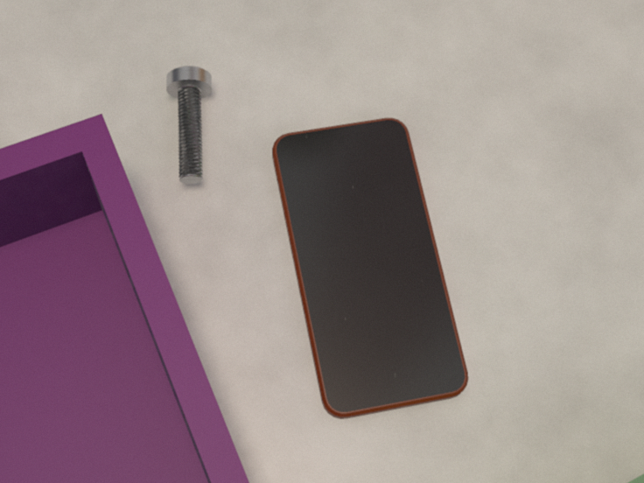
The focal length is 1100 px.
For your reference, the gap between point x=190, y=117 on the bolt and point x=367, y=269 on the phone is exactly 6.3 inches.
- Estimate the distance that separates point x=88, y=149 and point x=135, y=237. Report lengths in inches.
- 2.5 inches
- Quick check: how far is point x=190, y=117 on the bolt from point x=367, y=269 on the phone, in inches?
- 6.3 inches
